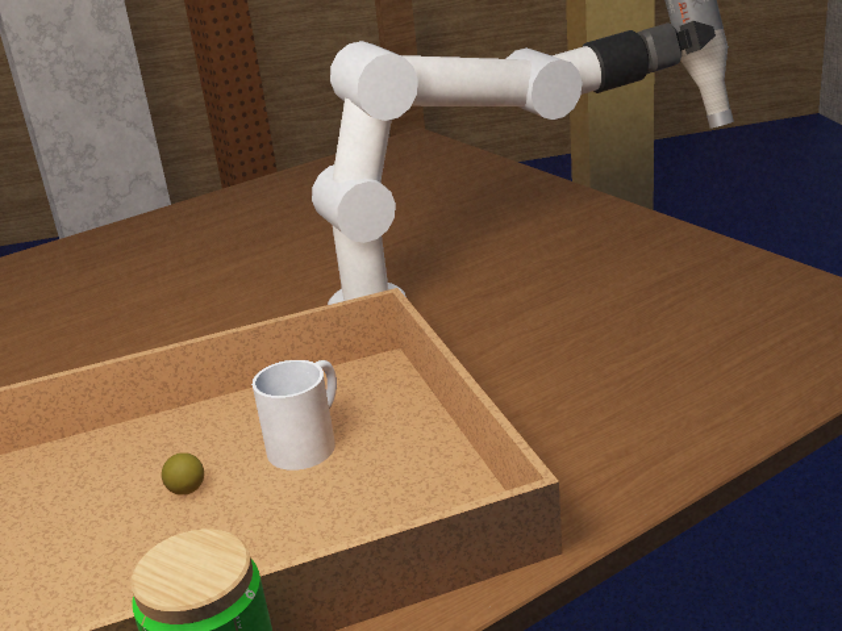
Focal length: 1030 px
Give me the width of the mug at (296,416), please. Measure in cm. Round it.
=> 7 cm
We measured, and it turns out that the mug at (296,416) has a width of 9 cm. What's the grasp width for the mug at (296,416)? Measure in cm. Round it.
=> 9 cm
